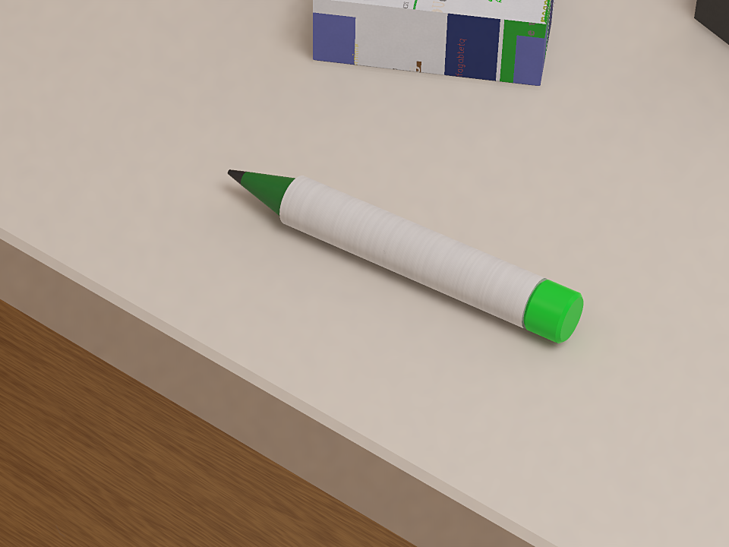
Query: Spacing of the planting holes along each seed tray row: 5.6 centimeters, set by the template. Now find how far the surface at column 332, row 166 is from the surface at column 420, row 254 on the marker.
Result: 6.1 centimeters
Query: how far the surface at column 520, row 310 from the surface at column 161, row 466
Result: 90.5 centimeters
